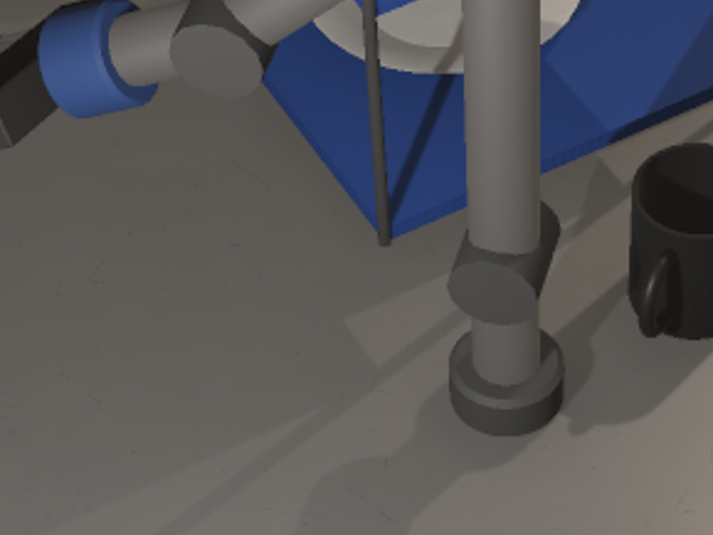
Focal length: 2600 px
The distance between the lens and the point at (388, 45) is 1.78 metres.
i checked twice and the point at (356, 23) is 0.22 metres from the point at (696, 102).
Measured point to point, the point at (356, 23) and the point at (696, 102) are 0.22 metres apart.
